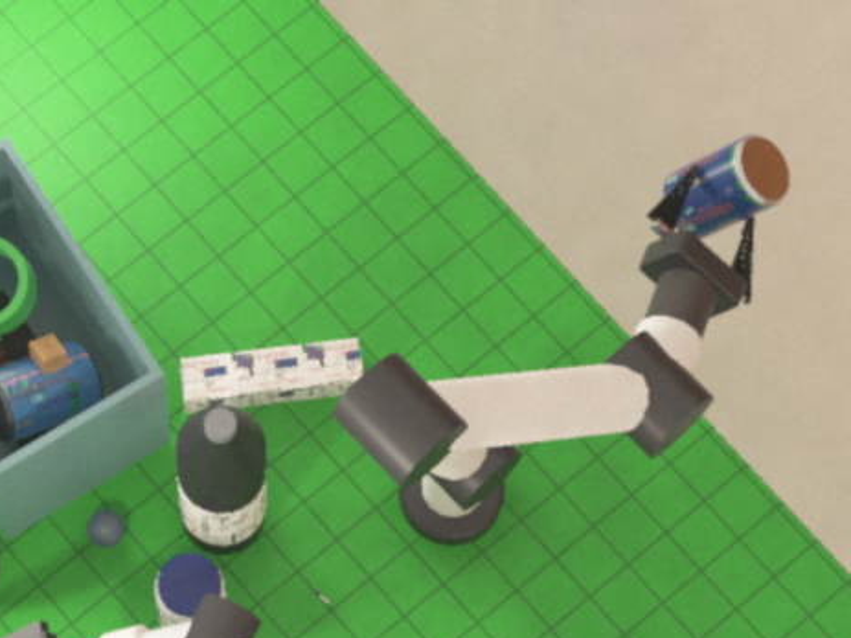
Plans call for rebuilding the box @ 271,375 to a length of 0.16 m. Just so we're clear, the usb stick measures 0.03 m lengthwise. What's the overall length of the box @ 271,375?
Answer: Around 0.19 m, longest side.
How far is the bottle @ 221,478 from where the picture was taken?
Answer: About 2.78 m.
